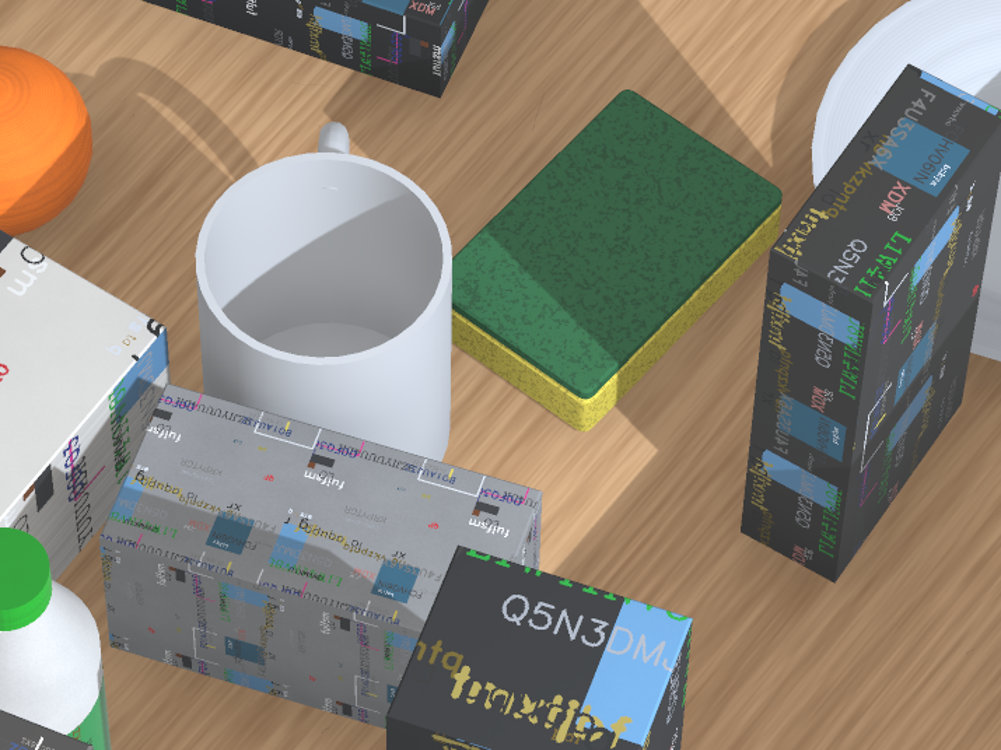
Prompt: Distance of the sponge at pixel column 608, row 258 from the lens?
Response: 183 cm

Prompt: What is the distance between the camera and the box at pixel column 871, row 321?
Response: 165 cm

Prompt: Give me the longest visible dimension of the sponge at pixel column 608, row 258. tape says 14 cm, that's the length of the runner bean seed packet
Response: 12 cm

